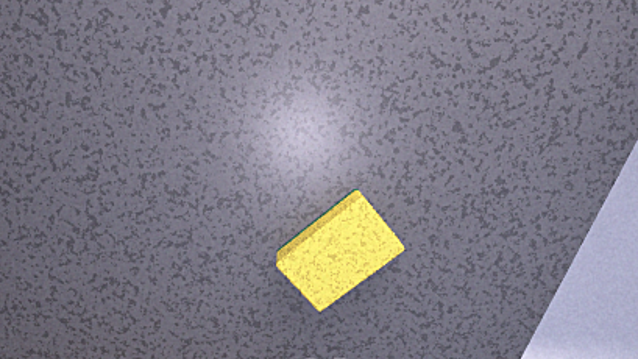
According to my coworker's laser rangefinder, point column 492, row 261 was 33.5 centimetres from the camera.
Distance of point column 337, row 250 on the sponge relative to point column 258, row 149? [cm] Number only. 9.2
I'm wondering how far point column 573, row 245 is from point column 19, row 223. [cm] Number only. 42.4
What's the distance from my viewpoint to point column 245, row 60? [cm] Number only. 28.6
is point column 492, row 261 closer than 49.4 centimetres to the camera Yes
